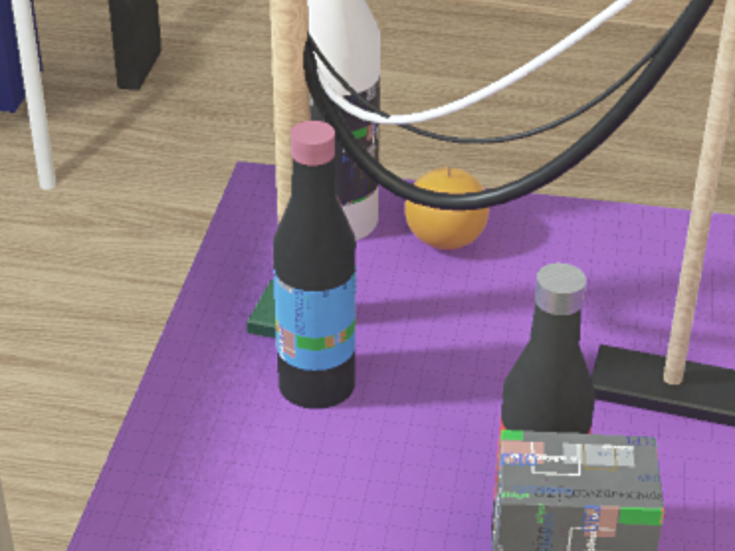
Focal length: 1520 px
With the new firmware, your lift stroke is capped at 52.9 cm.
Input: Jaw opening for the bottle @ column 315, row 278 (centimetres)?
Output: 5.8 cm
